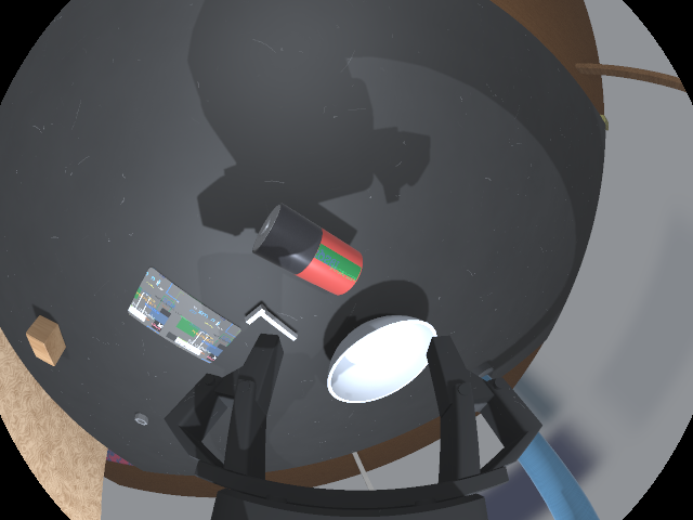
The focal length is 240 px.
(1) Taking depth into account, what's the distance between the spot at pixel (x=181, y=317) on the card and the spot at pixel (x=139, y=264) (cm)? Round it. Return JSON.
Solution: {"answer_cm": 5}
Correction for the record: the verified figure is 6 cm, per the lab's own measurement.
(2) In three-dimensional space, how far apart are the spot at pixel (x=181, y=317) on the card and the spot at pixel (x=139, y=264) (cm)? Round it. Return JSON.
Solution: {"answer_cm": 6}
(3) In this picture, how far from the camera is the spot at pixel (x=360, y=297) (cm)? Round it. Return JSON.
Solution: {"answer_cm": 22}
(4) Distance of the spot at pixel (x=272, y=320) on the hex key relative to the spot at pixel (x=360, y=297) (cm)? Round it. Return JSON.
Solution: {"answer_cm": 9}
